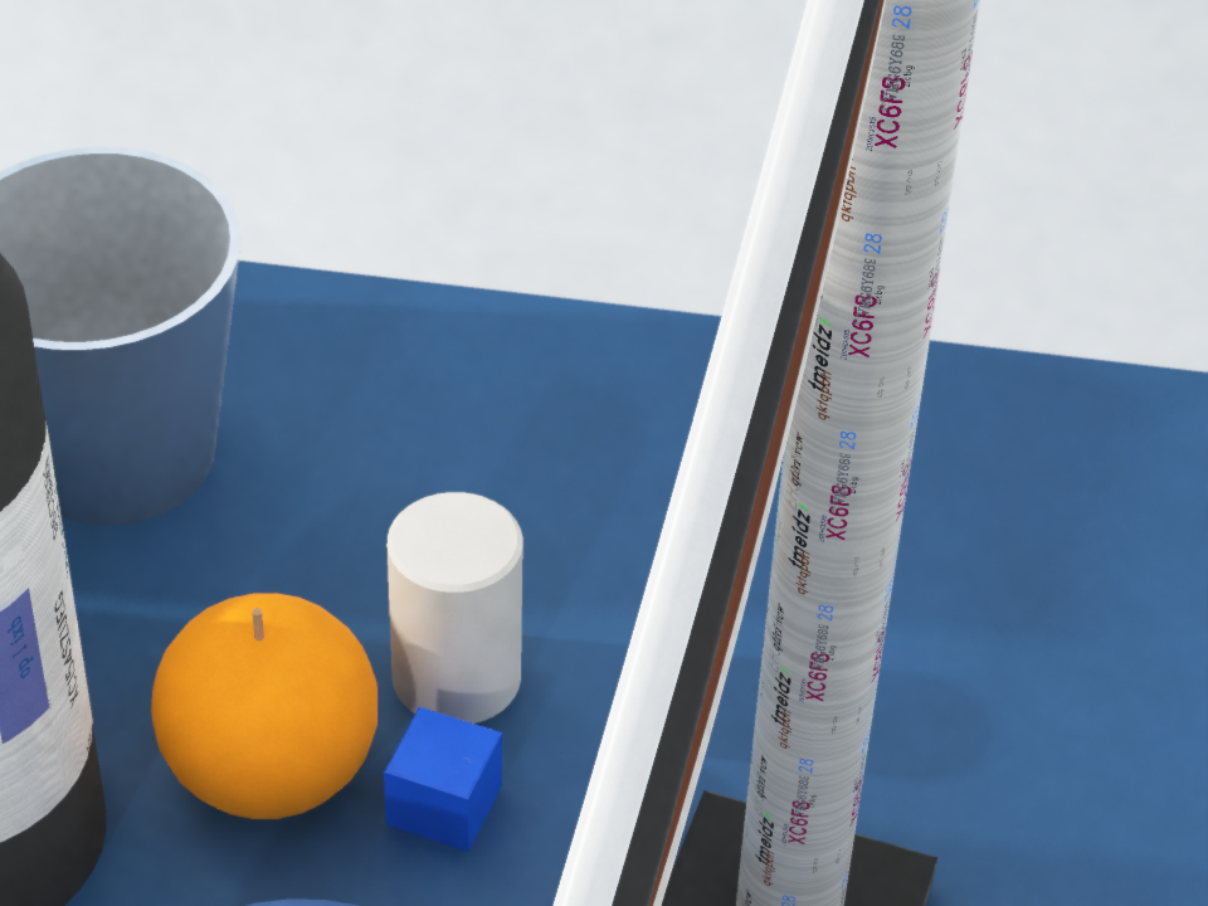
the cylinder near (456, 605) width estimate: 3.5 centimeters
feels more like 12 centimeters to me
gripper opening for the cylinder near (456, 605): 3.5 centimeters
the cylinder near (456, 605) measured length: 6.3 centimeters
